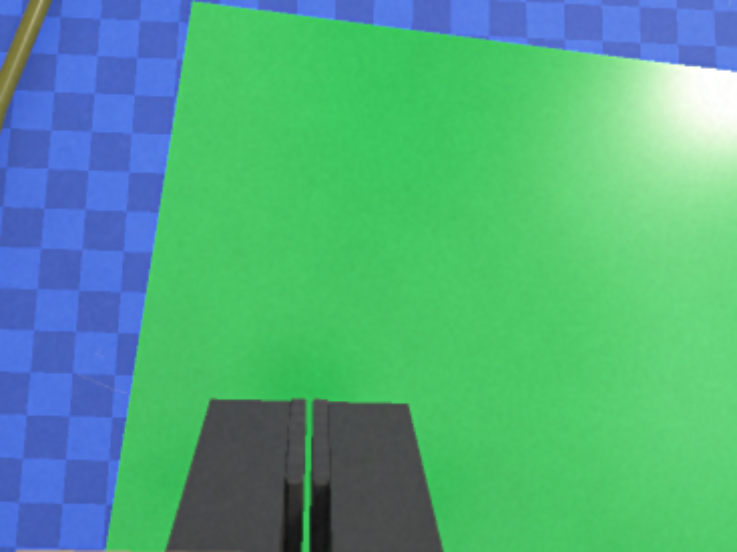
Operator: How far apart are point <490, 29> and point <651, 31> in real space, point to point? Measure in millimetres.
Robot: 40
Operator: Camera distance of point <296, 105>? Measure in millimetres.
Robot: 171
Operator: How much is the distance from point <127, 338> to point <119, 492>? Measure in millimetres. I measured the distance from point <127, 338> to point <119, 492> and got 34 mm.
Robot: 34
